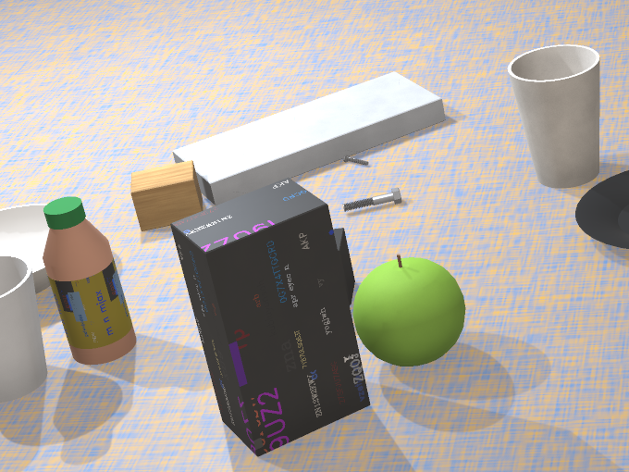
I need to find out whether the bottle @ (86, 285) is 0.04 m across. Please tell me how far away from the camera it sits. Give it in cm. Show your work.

Physical size ≈ 5.2 cm
Edge pixels: (51, 289), (116, 270)
Apparent size = √((116 − 51)² + (289 − 270)²) = 68 px
Focal length ≈ 1670 px
Distance = focal length × physical size / apparent size = 1670 × 5.2 / 68 = 127.7 cm
